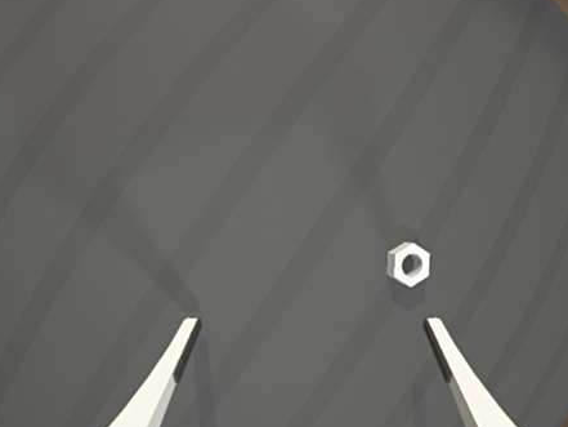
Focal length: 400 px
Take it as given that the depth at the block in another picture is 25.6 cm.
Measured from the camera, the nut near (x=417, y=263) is 16.5 cm away.
